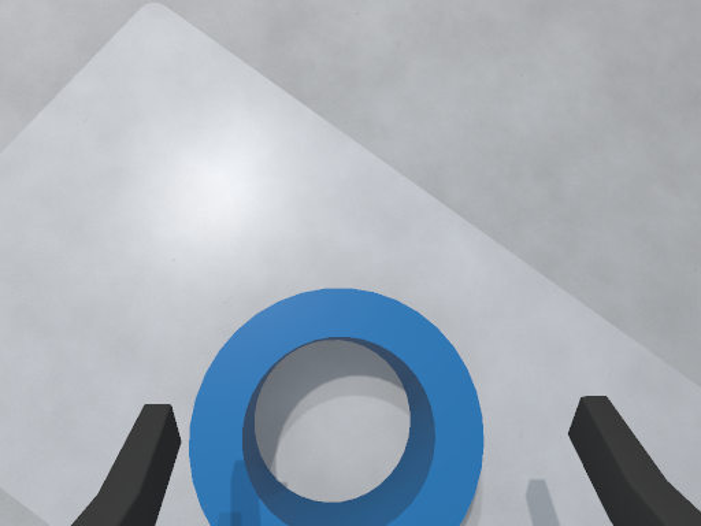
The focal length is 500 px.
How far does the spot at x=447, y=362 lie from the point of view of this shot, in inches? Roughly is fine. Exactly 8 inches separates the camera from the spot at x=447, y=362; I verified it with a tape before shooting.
8
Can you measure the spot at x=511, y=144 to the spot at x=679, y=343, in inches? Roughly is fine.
6
